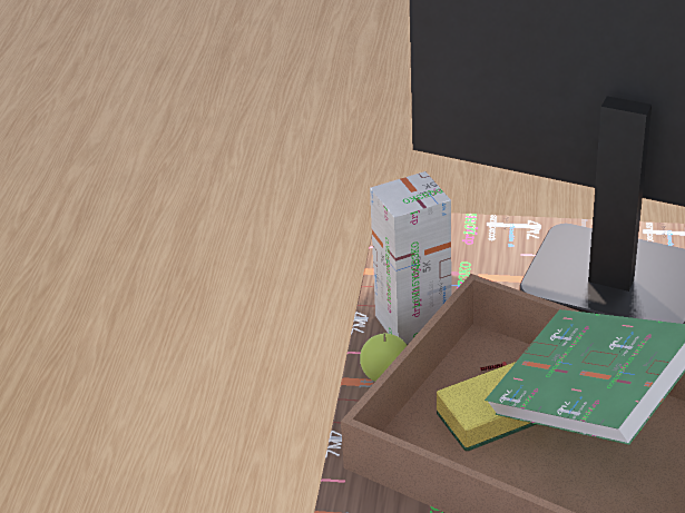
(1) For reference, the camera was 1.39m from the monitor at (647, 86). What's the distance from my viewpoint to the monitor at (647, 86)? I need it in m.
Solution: 1.39m.
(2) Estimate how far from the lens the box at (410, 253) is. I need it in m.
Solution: Approx. 1.41m.
